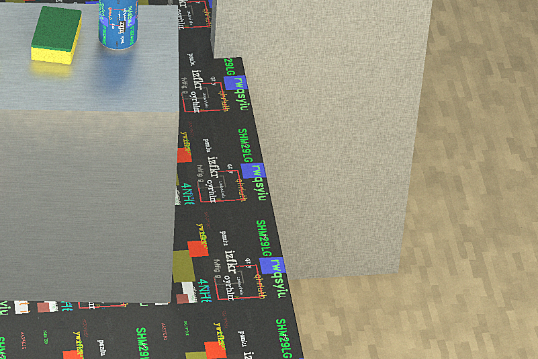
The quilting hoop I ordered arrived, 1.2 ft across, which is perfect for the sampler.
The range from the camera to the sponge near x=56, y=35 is 14.2 ft.
